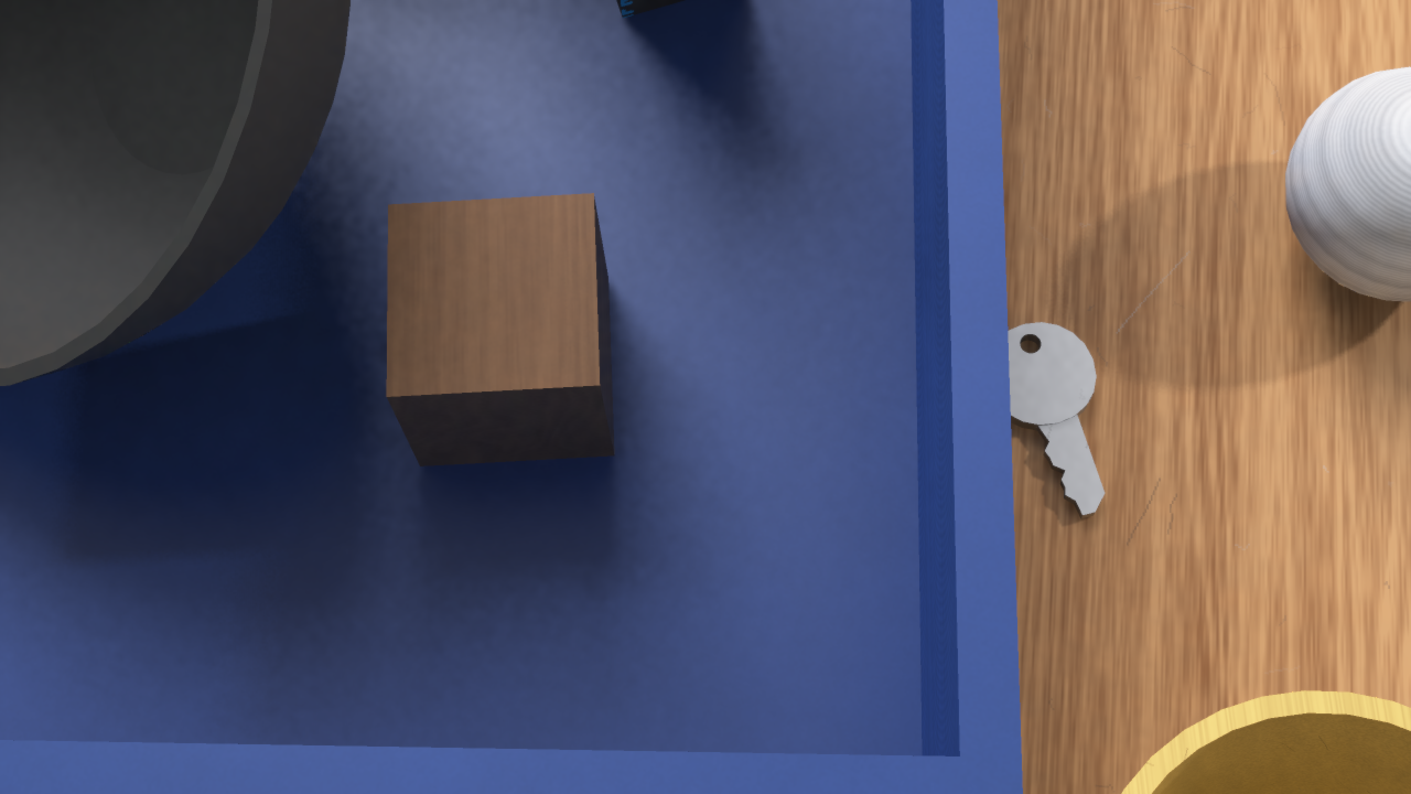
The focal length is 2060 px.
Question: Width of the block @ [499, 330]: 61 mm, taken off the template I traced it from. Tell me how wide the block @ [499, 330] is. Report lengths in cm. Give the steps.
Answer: Physical span ≈ 6.1 cm (your figure)
Answer: 6.1 cm
